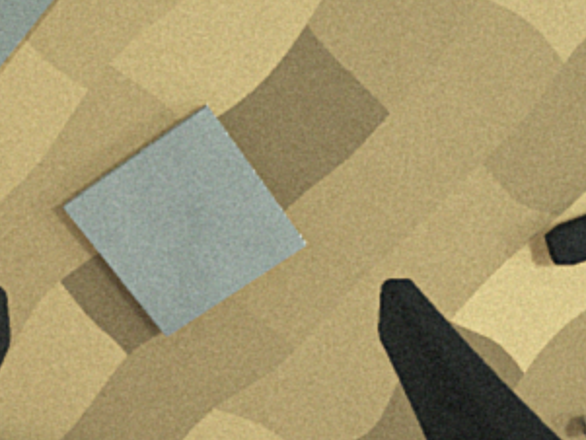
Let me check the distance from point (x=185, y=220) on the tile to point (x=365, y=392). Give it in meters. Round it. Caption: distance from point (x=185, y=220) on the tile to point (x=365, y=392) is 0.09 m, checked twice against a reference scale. 0.09 m
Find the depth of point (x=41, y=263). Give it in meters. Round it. about 0.24 m
